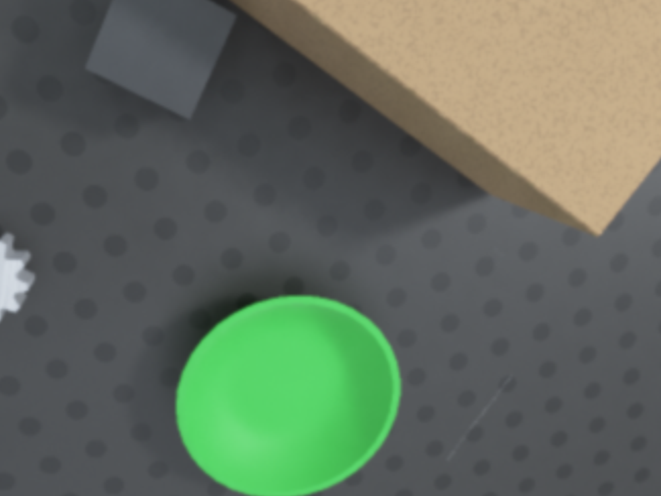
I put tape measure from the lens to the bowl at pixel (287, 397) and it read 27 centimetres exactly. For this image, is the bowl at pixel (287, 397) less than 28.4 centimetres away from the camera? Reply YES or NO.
YES.
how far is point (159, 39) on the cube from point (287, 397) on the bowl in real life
16 centimetres.
